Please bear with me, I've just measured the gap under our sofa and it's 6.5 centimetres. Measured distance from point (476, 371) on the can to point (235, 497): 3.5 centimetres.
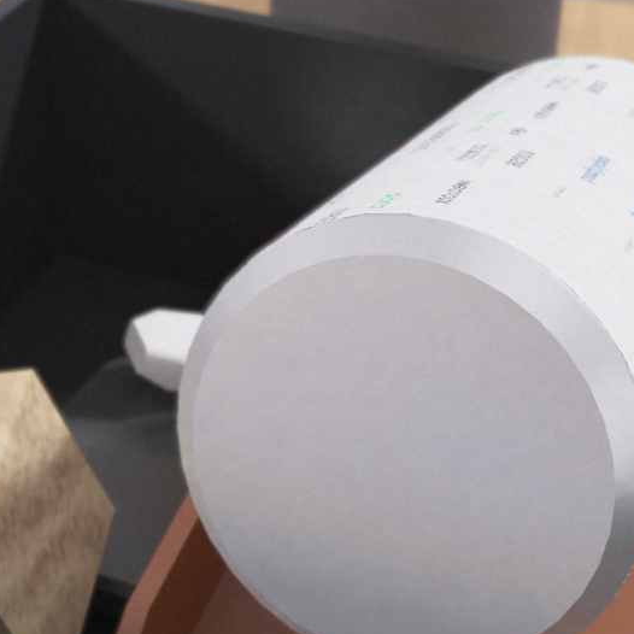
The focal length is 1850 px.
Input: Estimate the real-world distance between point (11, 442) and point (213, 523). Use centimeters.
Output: 5 centimetres
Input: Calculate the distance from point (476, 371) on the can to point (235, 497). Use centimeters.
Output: 3.5 centimetres
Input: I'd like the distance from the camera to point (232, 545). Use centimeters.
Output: 22.2 centimetres
